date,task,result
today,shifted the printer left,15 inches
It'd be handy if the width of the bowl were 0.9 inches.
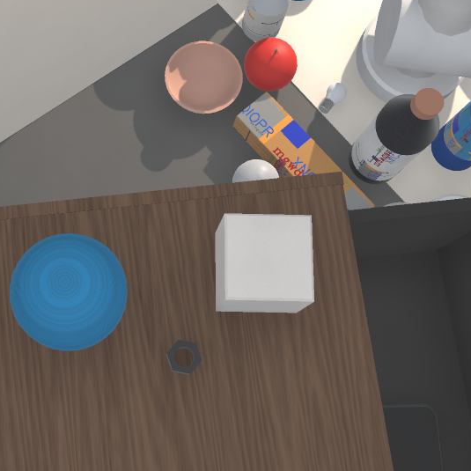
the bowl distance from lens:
39.2 inches
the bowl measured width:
3.8 inches
